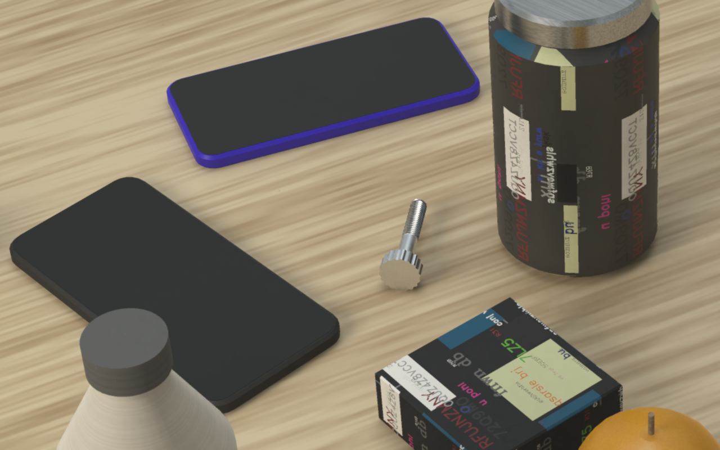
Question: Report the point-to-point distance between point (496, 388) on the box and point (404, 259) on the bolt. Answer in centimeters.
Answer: 10 cm

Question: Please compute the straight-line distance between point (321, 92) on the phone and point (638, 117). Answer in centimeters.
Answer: 21 cm

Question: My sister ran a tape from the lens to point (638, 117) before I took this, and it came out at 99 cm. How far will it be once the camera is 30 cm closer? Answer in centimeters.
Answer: 69 cm

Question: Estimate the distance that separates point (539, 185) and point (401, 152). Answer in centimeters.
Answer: 13 cm

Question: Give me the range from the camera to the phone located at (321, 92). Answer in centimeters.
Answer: 115 cm

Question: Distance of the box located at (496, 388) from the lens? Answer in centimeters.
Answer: 95 cm

